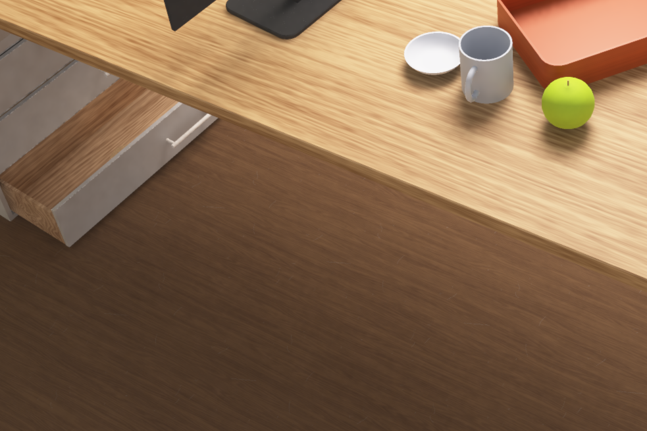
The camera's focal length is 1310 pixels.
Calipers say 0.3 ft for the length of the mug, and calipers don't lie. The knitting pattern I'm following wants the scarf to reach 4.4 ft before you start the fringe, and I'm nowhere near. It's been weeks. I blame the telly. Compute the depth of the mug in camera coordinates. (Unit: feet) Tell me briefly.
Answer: It's 5 ft away.
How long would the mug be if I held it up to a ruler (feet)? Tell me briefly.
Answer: The stated value is 0.3 ft.
